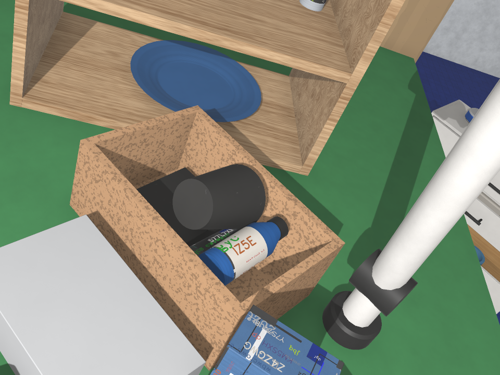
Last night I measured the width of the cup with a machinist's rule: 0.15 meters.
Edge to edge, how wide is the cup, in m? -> 0.15 meters
